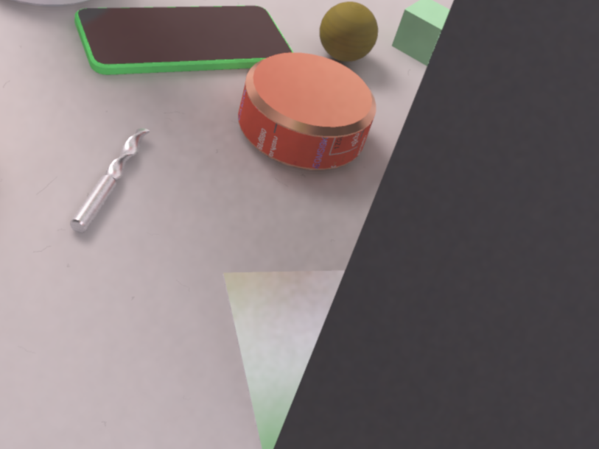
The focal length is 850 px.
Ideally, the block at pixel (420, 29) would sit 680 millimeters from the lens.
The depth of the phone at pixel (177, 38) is 588 millimeters.
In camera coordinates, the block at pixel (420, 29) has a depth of 640 millimeters.
